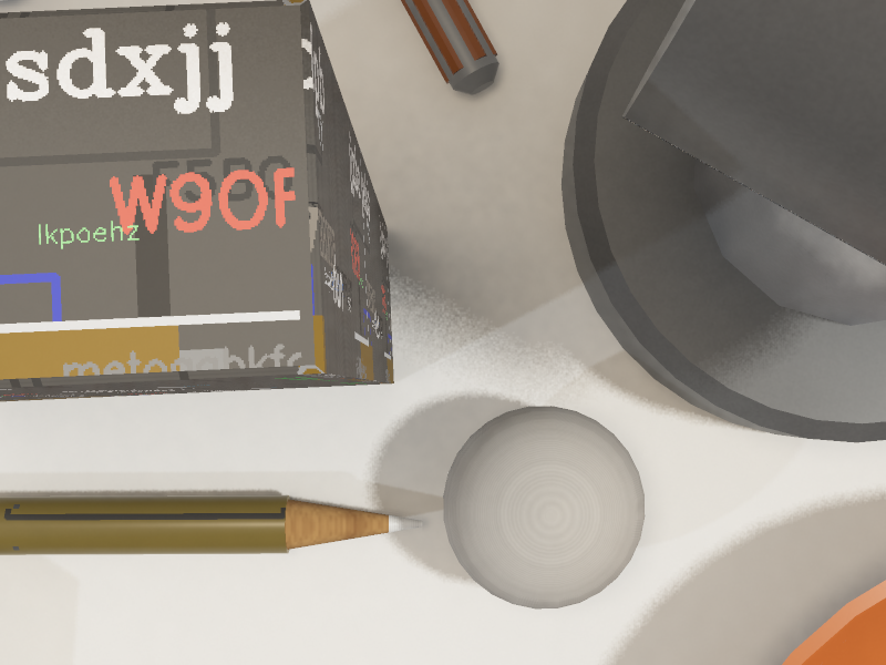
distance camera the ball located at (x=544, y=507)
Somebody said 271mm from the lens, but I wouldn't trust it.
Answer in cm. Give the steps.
Real size ~ 4.1 cm
Edge pixels: (443, 507), (644, 507)
Size in pixels = 644 - 443 = 201 px
Focal length ~ 1330 px
Distance = focal length * real size / size in pixels = 1330 * 4.1 / 201 = 27.1 cm
